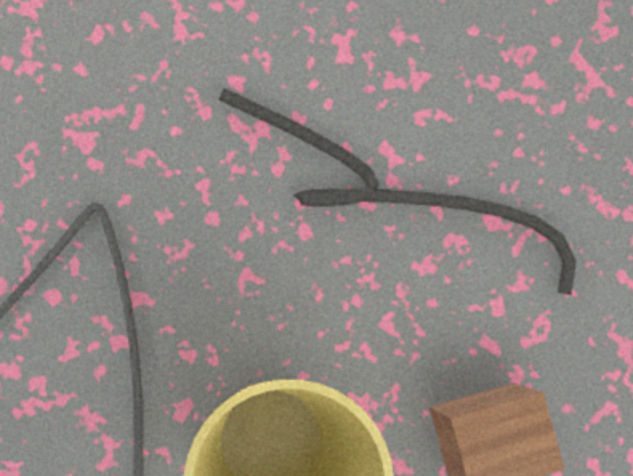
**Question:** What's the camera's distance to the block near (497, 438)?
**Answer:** 295mm

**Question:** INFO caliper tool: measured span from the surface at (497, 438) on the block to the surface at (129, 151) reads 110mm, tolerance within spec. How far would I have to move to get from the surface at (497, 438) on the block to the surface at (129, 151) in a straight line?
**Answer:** 110mm

